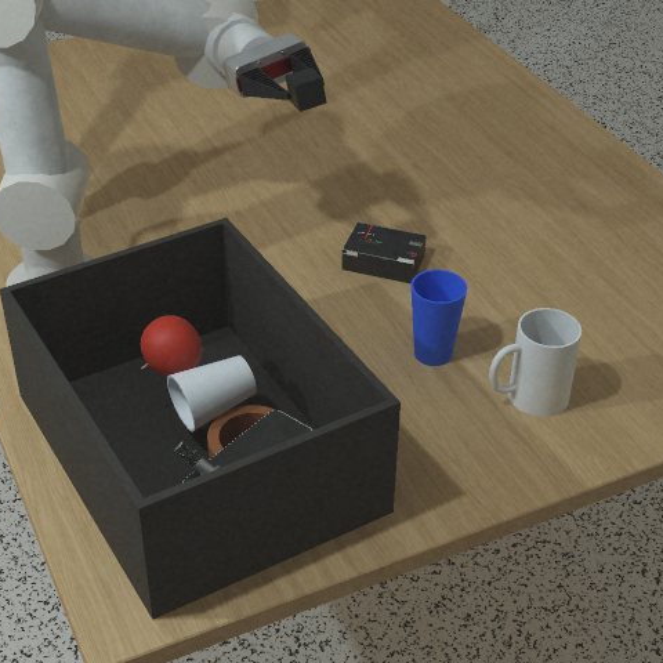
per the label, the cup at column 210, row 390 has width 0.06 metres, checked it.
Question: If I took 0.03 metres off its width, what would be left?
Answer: 0.03 metres.

